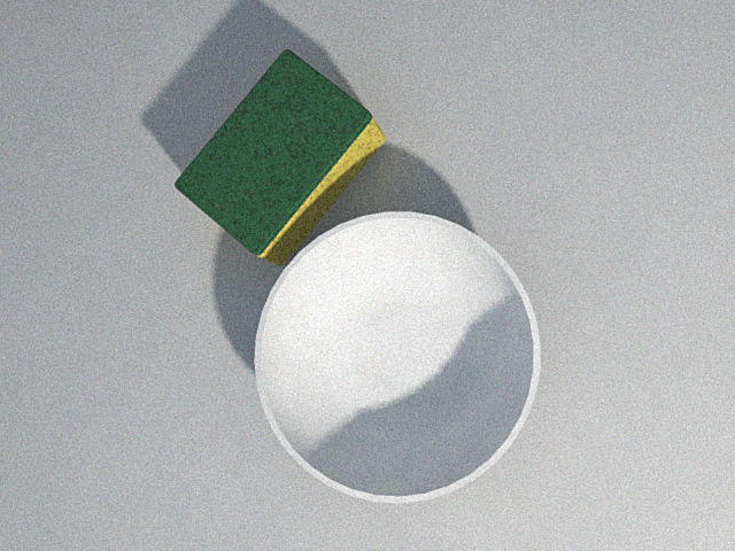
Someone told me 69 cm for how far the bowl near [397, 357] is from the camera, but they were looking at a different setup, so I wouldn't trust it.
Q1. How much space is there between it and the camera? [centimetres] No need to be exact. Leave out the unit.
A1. 40

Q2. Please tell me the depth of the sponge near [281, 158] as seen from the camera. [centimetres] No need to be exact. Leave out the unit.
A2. 39

